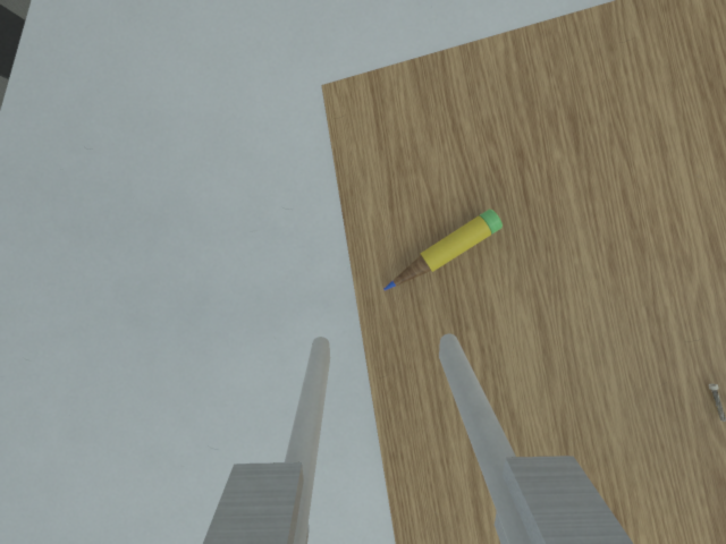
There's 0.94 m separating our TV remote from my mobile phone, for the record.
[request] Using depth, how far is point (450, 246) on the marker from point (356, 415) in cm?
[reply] 15.7
